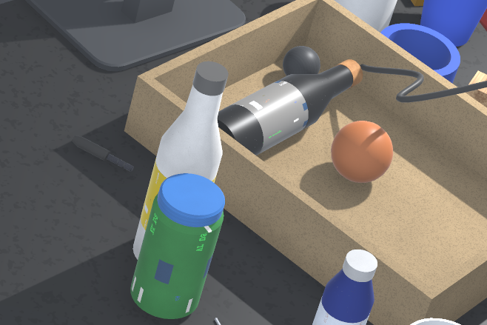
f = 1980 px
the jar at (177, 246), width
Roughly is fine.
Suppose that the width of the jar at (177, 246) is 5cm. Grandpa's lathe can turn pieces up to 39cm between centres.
5cm
